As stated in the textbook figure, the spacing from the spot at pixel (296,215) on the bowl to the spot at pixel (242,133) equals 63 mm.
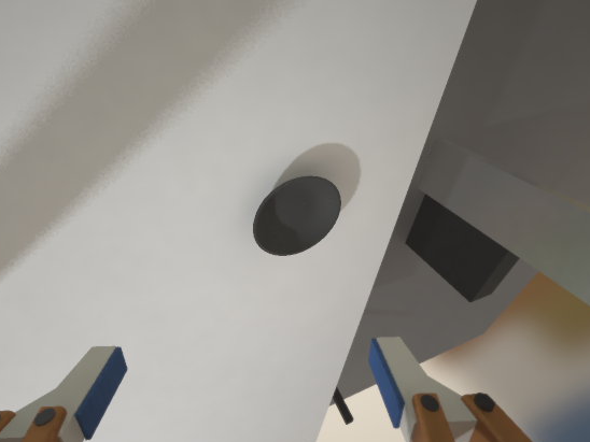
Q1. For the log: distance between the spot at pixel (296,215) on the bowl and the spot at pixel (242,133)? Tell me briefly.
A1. Using the given value, 63 mm.

